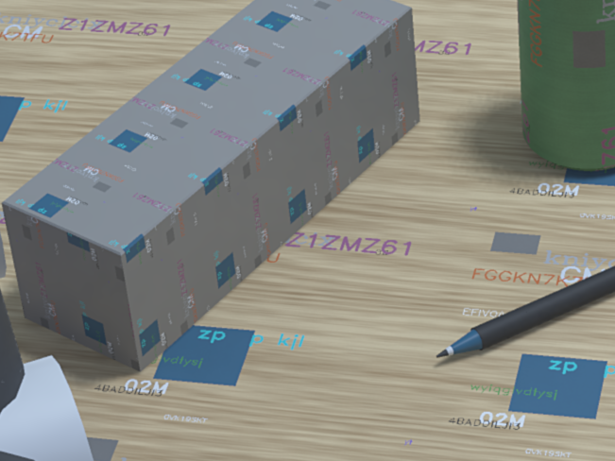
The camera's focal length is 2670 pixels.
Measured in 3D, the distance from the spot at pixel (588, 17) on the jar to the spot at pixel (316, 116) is 13.1 centimeters.
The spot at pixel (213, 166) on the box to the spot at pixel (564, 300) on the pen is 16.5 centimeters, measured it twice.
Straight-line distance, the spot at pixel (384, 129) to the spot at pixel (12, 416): 36.2 centimeters.
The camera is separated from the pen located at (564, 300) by 117 centimeters.
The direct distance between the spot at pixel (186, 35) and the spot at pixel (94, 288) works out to 24.9 centimeters.
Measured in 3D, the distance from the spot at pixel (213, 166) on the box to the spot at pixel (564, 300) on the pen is 16.5 centimeters.
